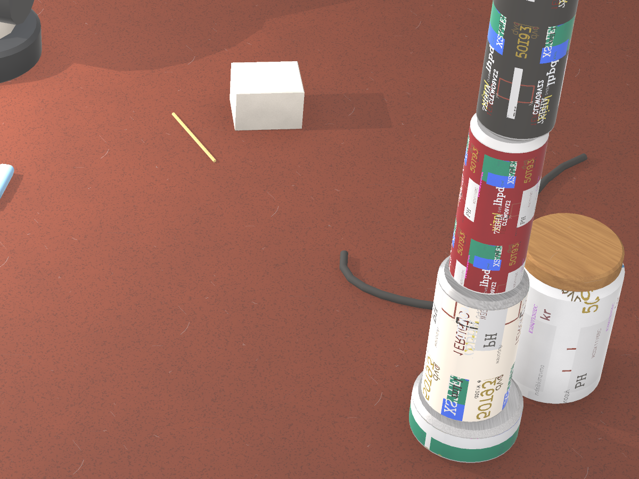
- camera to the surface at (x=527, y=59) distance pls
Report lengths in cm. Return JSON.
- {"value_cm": 112}
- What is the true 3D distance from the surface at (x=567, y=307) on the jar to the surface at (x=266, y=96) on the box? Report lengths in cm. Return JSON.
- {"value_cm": 42}
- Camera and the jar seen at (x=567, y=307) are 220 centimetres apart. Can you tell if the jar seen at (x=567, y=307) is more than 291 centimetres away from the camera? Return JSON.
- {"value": false}
